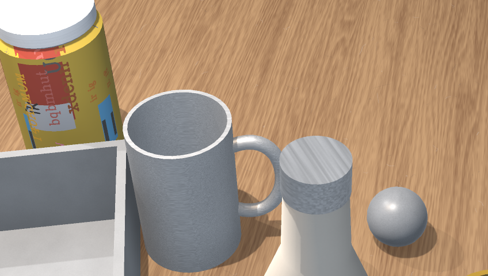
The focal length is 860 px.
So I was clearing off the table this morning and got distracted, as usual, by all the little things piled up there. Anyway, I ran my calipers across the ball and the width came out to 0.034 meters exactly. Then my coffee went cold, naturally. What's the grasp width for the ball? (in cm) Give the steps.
Physical span ≈ 3.4 cm (your figure)
Answer: 3.4 cm
